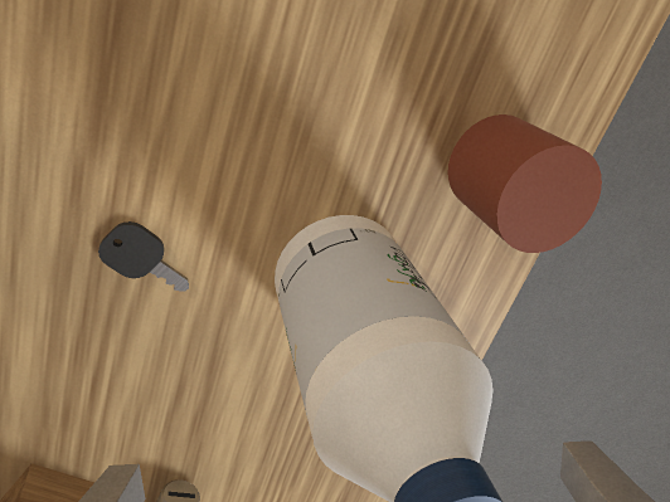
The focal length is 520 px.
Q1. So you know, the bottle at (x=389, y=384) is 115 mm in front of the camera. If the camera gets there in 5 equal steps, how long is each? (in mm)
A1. 23

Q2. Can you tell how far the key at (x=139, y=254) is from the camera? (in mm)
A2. 169

